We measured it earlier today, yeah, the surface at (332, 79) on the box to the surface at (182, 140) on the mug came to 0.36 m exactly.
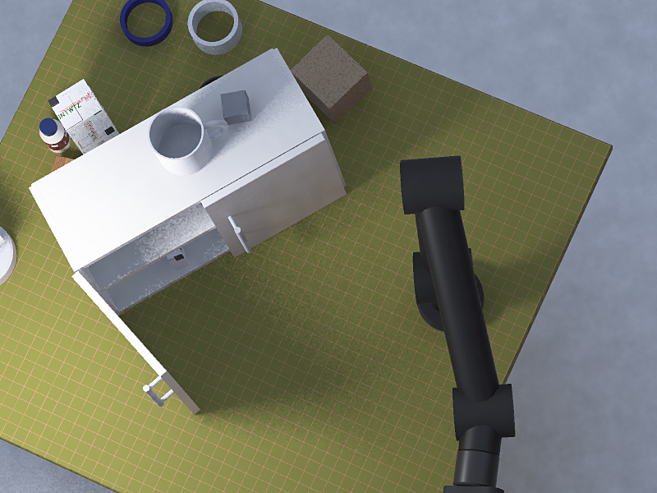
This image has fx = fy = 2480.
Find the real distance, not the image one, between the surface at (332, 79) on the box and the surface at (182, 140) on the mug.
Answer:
It comes to 0.36 m.
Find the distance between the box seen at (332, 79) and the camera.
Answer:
The camera is 4.14 m from the box seen at (332, 79).
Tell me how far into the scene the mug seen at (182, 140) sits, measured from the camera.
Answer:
The camera is 3.89 m from the mug seen at (182, 140).
